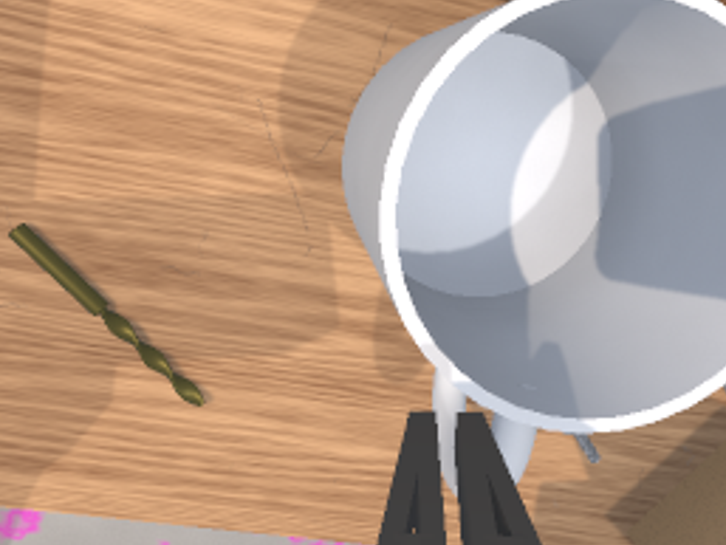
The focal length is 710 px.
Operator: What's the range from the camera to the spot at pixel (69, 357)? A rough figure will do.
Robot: 0.23 metres
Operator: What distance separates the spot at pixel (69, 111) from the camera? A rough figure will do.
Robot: 0.21 metres
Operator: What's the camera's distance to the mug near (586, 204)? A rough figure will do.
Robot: 0.23 metres
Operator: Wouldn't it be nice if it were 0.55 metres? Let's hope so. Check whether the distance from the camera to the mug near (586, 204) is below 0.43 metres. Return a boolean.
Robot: true
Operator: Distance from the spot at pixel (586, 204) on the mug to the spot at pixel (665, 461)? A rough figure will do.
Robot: 0.1 metres
